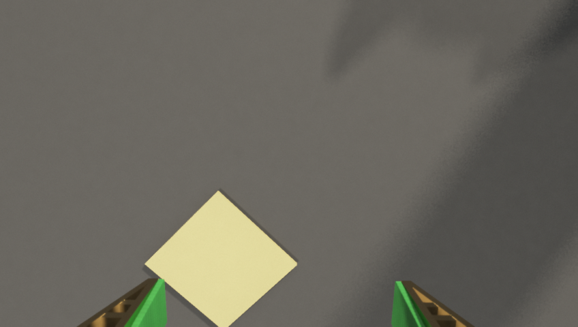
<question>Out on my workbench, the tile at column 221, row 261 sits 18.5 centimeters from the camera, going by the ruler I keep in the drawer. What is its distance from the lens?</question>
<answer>18.5 centimeters</answer>
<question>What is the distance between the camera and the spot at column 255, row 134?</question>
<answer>17.2 centimeters</answer>
